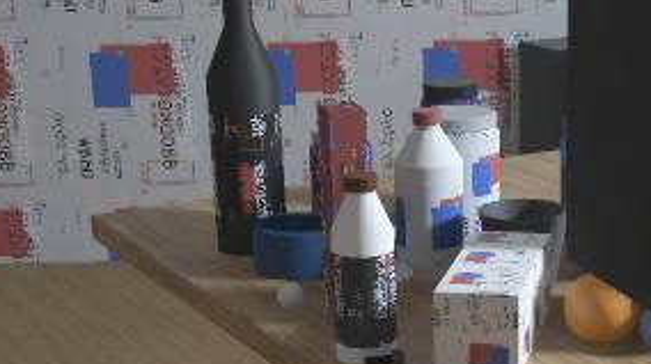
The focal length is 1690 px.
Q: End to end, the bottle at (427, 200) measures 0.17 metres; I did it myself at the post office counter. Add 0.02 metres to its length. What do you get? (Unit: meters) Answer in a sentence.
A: That would be 0.19 metres.
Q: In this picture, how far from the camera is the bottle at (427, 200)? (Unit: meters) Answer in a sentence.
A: The depth is 1.67 metres.
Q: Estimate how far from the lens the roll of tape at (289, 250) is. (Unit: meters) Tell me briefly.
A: 1.7 metres.
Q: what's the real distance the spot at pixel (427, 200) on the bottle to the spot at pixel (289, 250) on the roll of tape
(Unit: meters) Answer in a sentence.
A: It comes to 0.15 metres.
